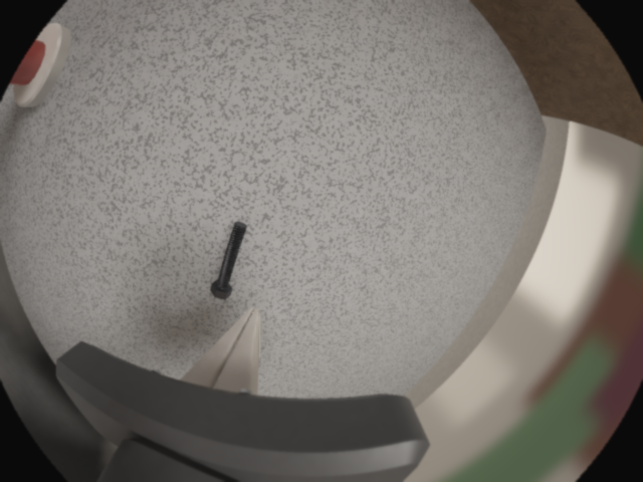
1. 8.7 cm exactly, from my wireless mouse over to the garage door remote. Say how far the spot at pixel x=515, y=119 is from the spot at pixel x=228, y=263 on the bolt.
Roughly 50.5 cm in a straight line.
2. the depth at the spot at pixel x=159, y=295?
It's about 18 cm away.
